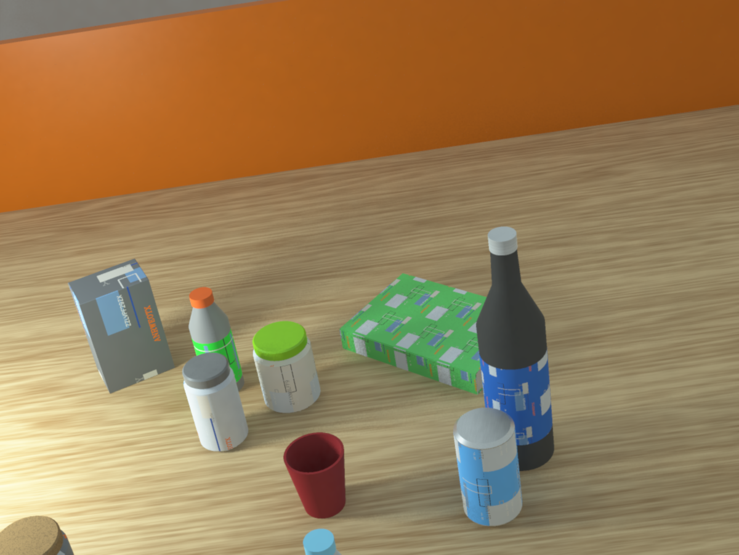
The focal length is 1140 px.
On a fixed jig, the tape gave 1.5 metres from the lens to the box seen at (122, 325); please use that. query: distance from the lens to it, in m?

Depth: 1.5 metres.

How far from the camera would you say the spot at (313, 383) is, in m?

1.4 metres from the camera.

